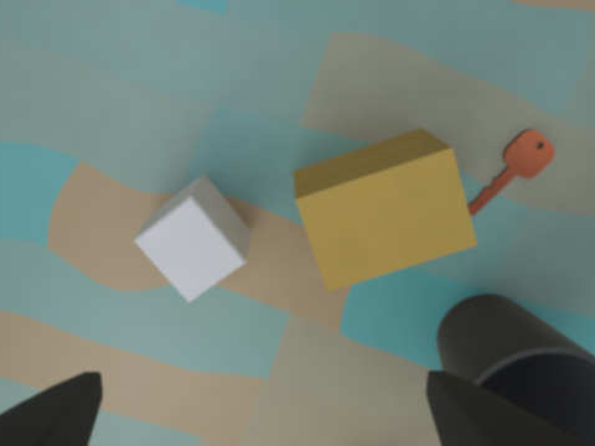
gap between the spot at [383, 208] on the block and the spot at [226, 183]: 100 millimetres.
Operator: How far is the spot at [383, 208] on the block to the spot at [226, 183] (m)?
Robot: 0.1 meters
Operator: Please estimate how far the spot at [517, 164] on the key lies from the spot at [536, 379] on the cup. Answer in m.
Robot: 0.128 meters
